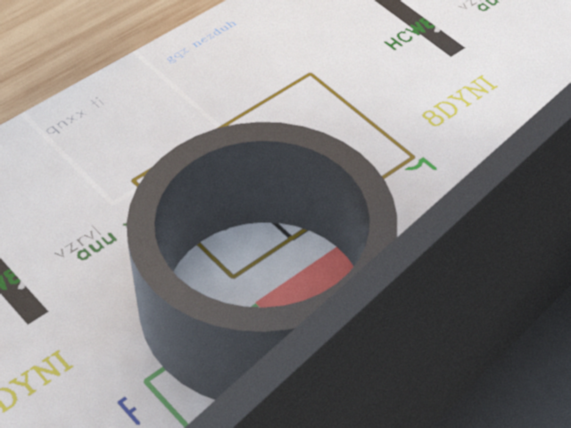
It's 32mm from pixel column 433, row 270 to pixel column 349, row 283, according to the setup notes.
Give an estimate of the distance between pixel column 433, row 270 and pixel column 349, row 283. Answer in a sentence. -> You said it's 32mm.
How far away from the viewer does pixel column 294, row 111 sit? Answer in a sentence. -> That's 556mm.
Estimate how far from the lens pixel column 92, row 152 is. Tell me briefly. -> 541mm.
